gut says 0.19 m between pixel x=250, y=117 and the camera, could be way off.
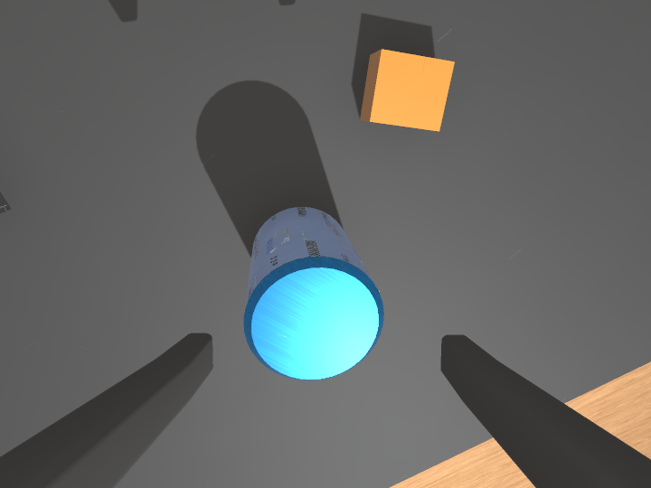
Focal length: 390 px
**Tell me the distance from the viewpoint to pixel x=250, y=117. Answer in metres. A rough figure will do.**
~0.26 m

